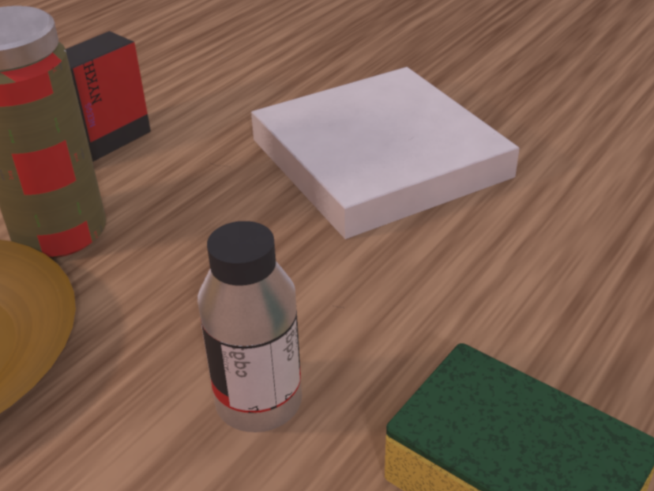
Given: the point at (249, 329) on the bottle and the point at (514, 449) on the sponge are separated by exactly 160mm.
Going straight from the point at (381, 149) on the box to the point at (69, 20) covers 524mm.
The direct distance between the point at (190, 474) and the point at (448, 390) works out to 164mm.
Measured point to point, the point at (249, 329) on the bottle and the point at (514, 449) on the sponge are 160mm apart.
